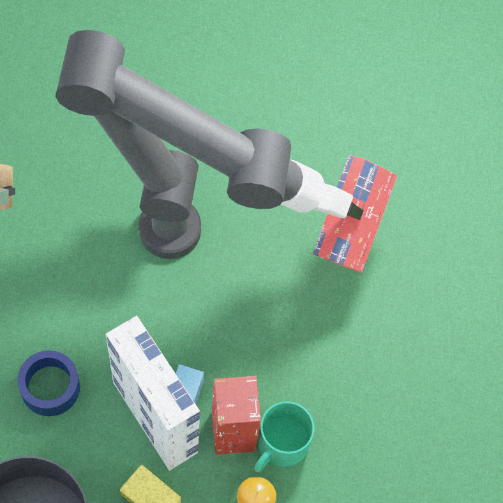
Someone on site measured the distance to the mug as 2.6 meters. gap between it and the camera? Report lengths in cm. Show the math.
Depth = 260.0 cm (given)
There's nothing to calculate: the depth is 260.0 cm.
